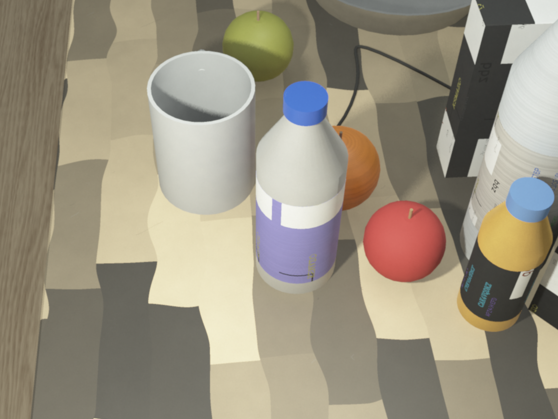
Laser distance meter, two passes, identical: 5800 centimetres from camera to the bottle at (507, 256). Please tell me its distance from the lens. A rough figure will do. That 5800 centimetres doesn't fit this picture. I'd estimate 60 centimetres.
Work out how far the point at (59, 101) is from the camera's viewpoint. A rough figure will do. It's 183 centimetres away.
